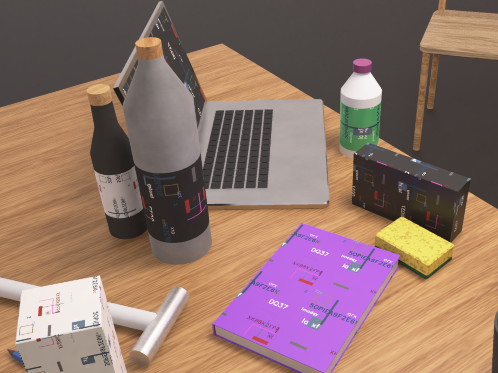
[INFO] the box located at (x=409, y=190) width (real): 9.2 centimetres.
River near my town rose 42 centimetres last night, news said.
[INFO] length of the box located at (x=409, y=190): 17.2 centimetres.
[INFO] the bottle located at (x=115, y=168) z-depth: 86.8 centimetres.
